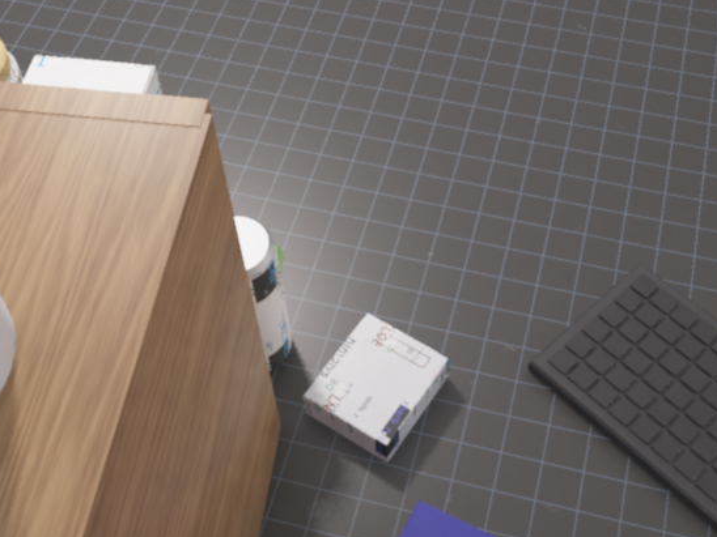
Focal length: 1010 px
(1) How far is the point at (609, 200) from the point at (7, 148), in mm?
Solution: 535 mm
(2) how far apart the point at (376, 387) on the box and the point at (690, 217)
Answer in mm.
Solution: 311 mm
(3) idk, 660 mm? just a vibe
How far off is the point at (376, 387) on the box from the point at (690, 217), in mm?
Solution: 311 mm
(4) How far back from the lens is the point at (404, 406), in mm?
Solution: 714 mm
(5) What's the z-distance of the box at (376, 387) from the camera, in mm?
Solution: 723 mm
